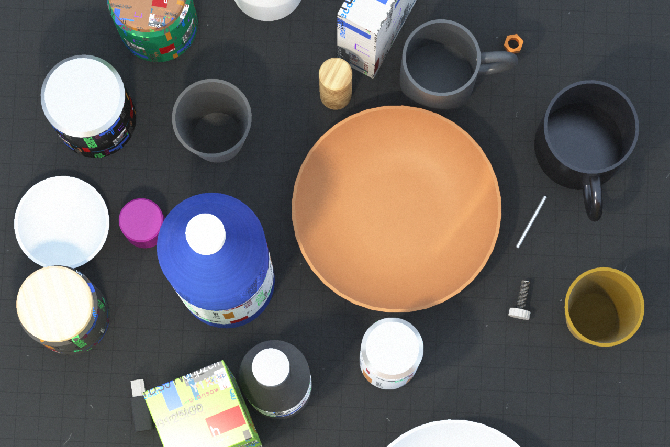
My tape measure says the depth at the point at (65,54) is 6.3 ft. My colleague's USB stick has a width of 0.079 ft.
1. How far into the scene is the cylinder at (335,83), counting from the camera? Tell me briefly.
6 ft from the camera.
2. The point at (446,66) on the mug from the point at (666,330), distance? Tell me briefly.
Straight line: 1 ft.
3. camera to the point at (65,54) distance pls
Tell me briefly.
6.3 ft.
